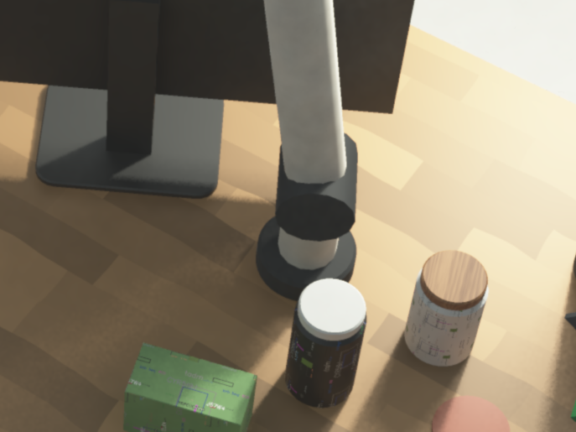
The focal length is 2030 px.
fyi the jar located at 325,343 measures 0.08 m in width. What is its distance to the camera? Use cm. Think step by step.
Physical size = 8.0 cm, as given
Edge pixels: (290, 337), (360, 348)
Size in pixels = sqrt((360 - 290)^2 + (348 - 337)^2) = 71 px
Depth = focal length * physical size / size in pixels = 2030 * 8.0 / 71 = 228.7 cm
